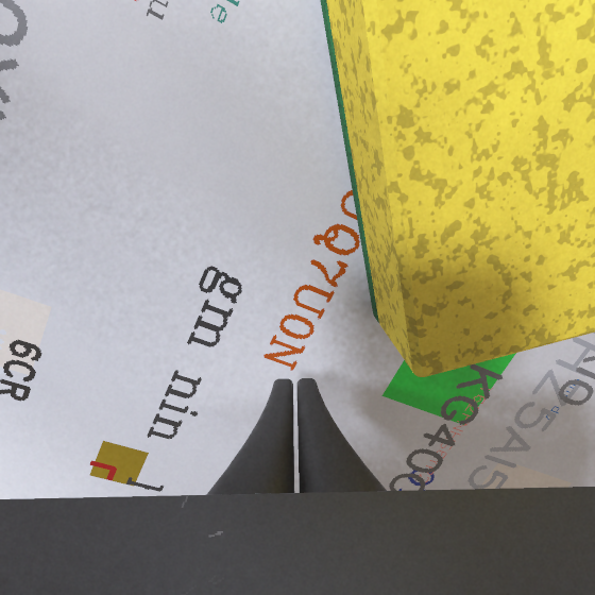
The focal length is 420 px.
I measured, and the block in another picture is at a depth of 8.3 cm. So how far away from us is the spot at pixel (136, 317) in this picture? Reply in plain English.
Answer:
Somewhere near 13.6 cm.
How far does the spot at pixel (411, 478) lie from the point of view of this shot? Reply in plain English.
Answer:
I'd say 17.7 cm.
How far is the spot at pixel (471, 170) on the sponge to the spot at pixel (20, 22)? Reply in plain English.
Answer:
~11.3 cm
